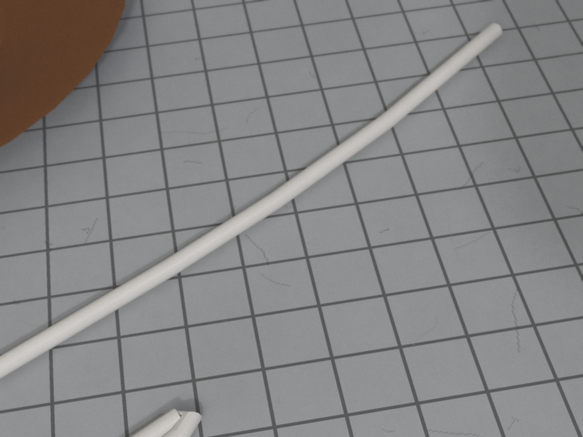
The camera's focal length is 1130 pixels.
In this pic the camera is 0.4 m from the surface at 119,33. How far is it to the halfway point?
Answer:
0.2 m
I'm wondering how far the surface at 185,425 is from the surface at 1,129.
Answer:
0.117 m
